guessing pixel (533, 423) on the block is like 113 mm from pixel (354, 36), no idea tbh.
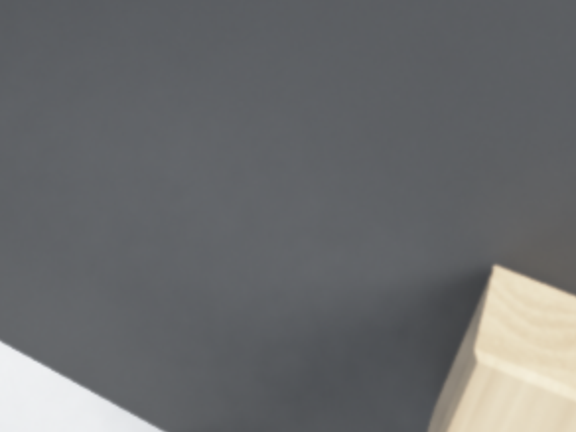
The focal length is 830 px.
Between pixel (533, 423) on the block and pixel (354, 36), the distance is 74 mm.
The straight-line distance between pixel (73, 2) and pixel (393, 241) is 77 mm.
